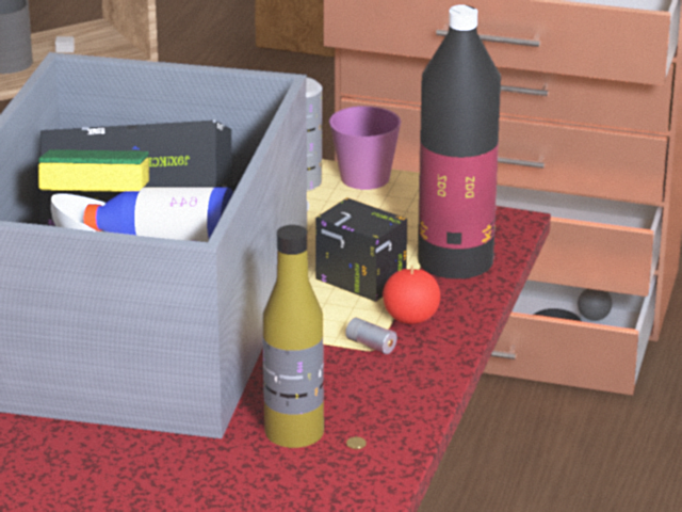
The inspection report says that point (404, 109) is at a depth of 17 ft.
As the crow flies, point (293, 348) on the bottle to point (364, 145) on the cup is 2.5 ft.
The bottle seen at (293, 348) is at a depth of 9.7 ft.
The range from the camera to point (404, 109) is 17 ft.
